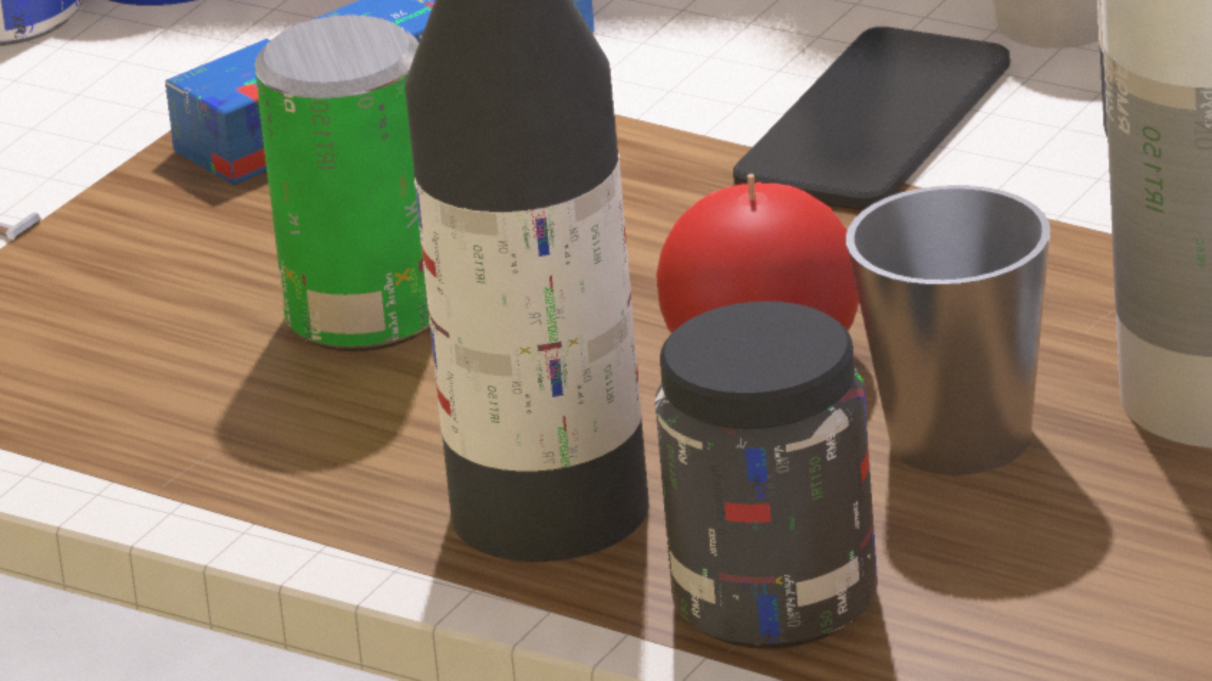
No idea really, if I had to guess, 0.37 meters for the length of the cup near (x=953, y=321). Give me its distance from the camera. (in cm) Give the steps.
Real size ≈ 11.1 cm
Edges: (948, 185), (948, 473)
Size in pixels = 473 - 185 = 288 px
Focal length ≈ 6040 px
Depth = focal length · real size / size in pixels = 6040 · 11.1 / 288 = 232.8 cm
